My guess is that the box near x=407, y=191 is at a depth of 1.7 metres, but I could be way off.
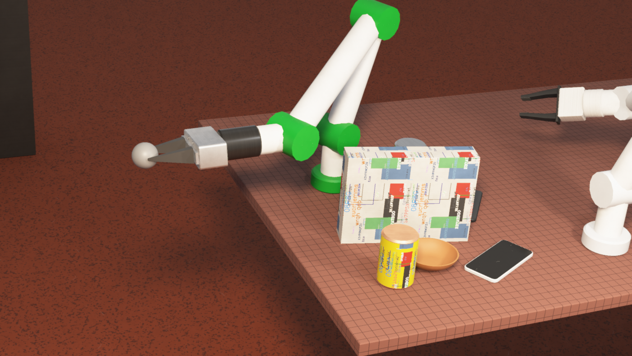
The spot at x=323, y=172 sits 2.4 metres from the camera.
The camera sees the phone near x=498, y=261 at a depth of 2.2 metres.
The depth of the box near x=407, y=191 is 2.2 metres.
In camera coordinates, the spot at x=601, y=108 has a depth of 2.4 metres.
